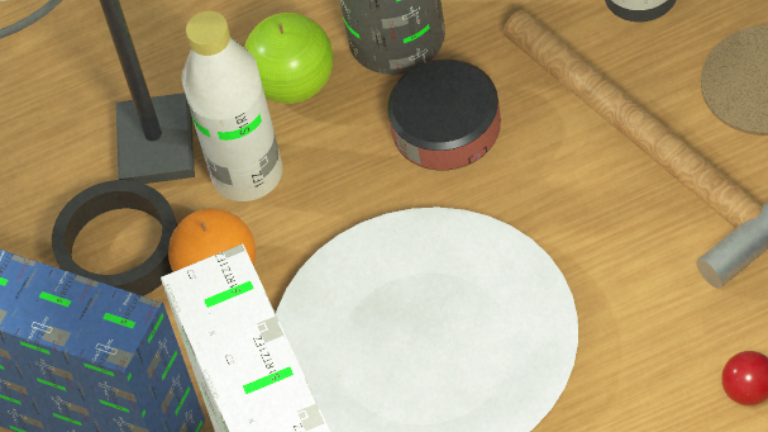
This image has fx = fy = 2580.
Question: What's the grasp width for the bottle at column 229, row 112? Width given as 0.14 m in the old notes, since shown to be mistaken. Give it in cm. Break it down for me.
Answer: Distance from the camera: about 190.0 cm
Edge pixels: (192, 115), (264, 96)
Span in the image = sqrt((264 - 192)^2 + (115 - 96)^2) = 74 px
True span = distance from the camera * span in the image / focal length = 190.0 * 74 / 2580 = 5.4 cm
